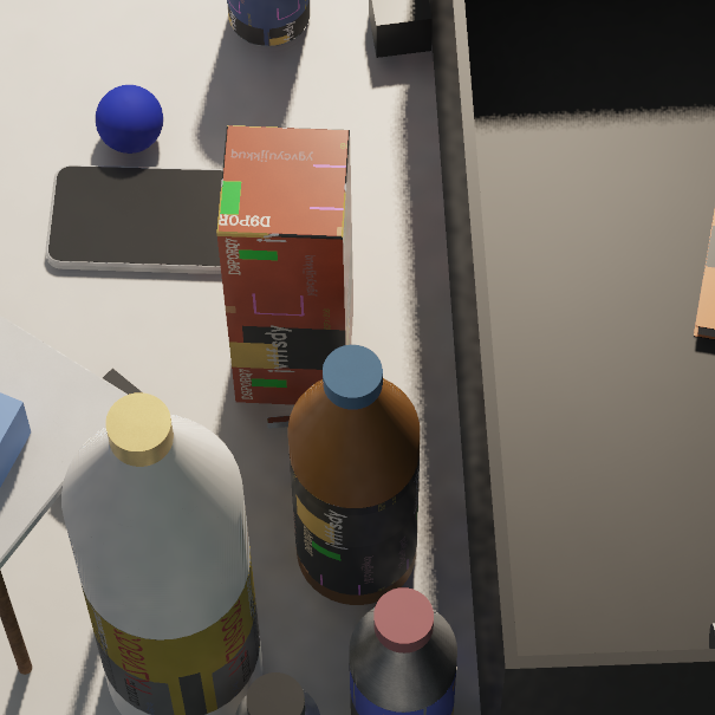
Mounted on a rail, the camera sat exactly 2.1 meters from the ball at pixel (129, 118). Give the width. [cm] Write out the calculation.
Depth = 210.0 cm (as stated)
Opposite edges: (95, 119), (162, 119)
Size in the image = 162 − 95 = 67 px
Focal length ≈ 2540 px
Actual size = depth × size in the image ÷ focal length = 210.0 × 67 ÷ 2540 = 5.5 cm
